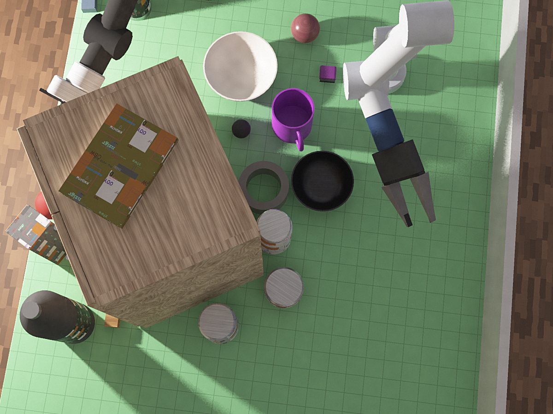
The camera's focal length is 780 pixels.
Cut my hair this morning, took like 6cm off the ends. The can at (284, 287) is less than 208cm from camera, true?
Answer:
Yes.
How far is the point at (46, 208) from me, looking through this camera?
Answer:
About 167cm.
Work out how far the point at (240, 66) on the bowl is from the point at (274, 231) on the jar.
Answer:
About 44cm.
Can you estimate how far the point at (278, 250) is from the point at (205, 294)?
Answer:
About 19cm.
